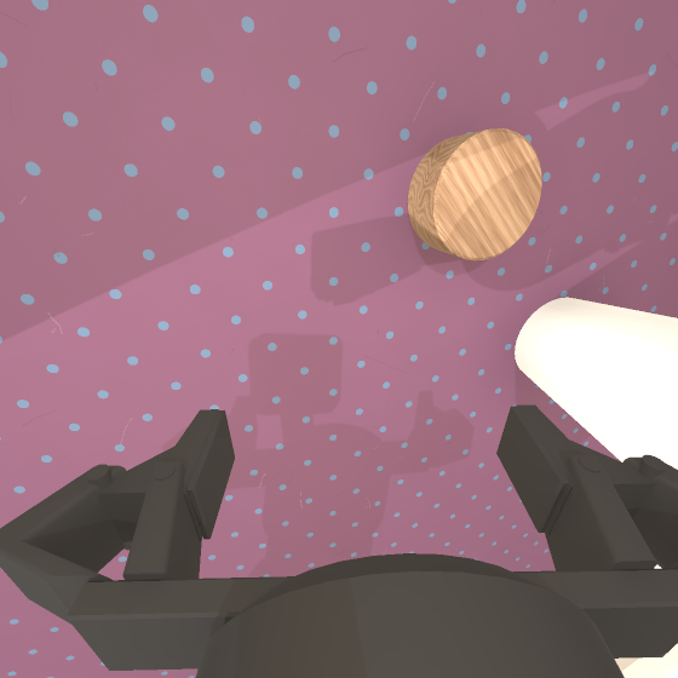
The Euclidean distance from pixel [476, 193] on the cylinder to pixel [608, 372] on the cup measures 95 mm.
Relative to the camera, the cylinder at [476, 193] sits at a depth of 138 mm.
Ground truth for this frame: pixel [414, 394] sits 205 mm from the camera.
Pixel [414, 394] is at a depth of 205 mm.
